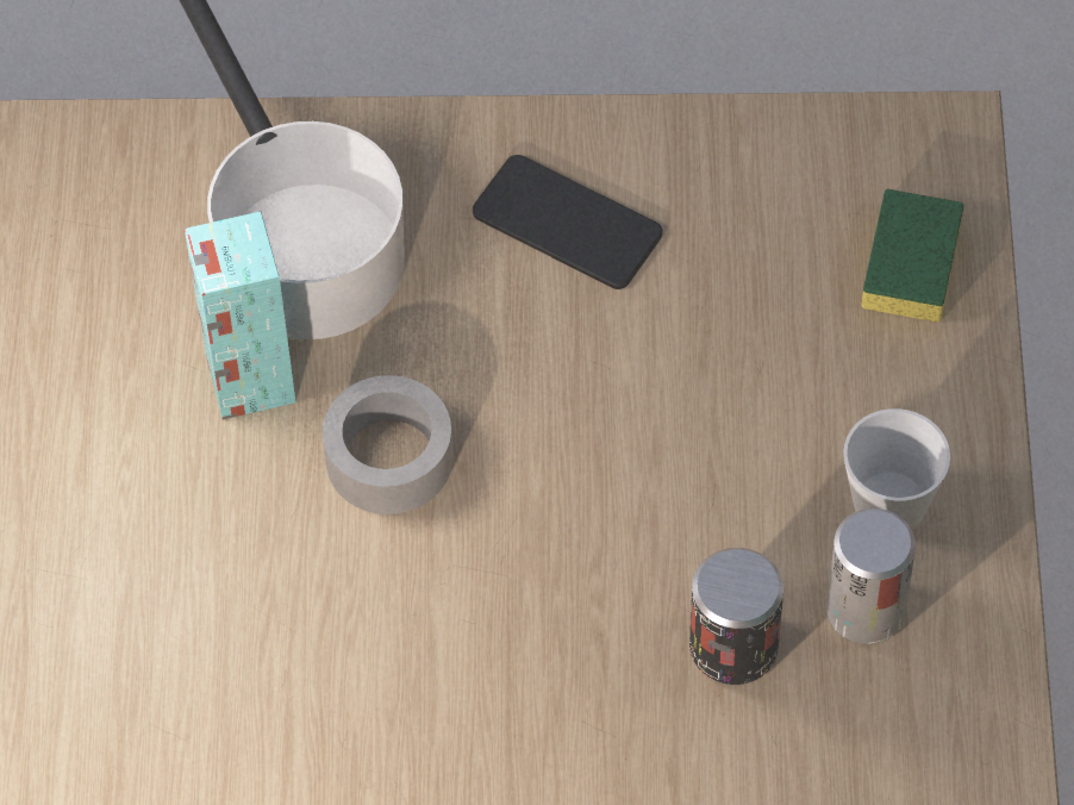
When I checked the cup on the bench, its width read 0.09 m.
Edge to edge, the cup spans 0.09 m.
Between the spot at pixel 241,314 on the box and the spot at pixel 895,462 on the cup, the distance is 0.58 m.
